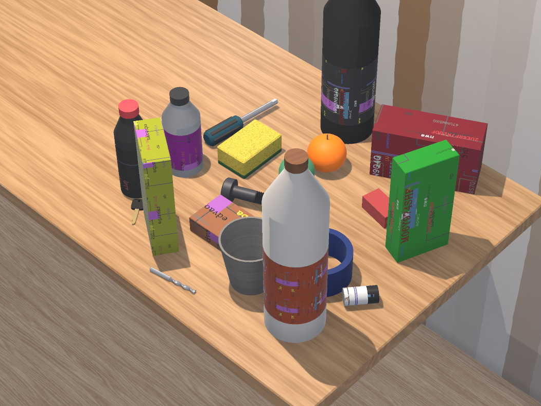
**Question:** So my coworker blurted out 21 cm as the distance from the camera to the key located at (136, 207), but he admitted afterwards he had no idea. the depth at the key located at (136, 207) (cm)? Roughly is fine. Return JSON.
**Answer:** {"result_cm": 193}

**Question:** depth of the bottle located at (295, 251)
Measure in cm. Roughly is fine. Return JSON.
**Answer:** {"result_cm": 161}

